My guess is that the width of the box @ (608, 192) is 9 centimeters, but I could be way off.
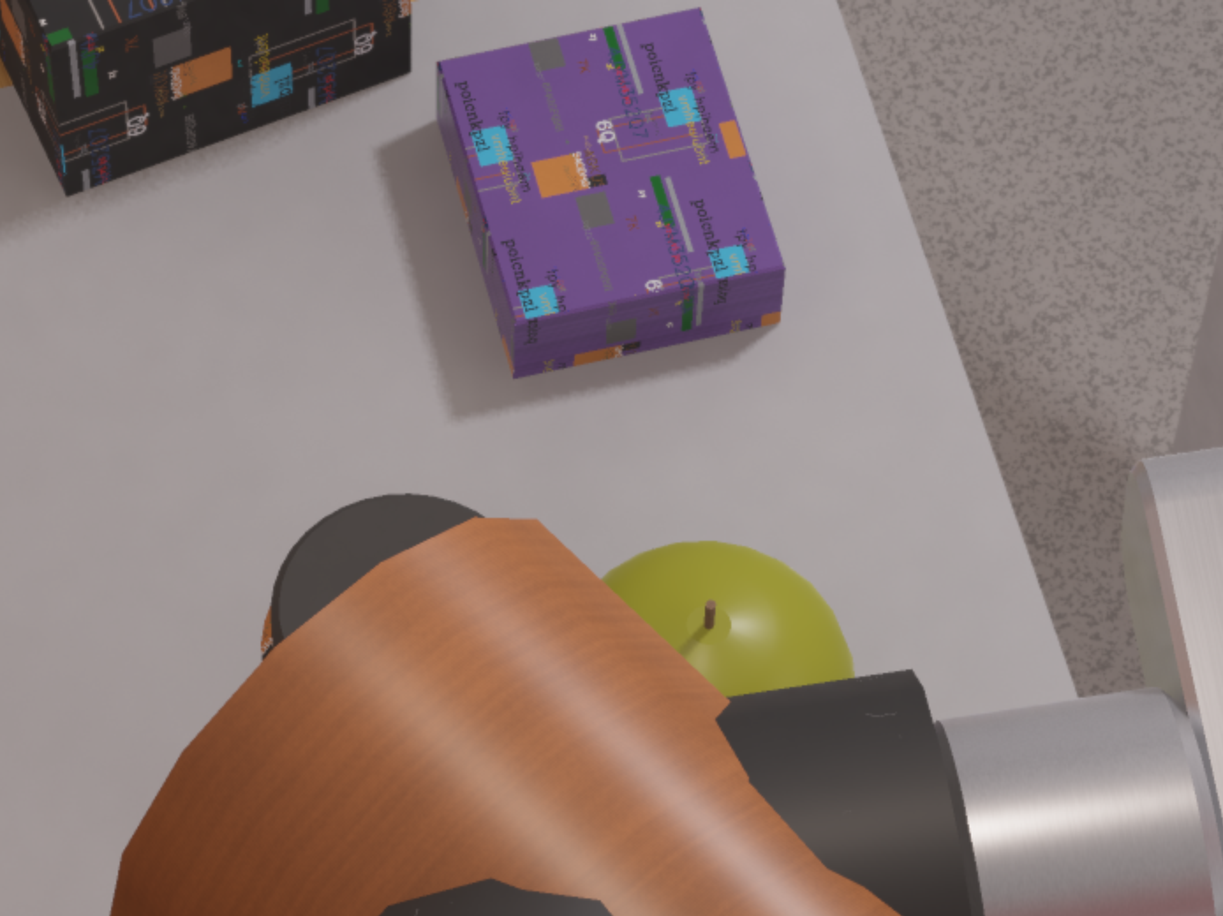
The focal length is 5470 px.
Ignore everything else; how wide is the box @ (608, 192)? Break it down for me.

Distance ≈ 141.8 cm
Edges: (468, 221), (749, 162)
Size in pixels = sqrt((749 - 468)^2 + (221 - 162)^2) = 287 px
Real size = distance * size in pixels / focal length = 141.8 * 287 / 5470 = 7.4 cm
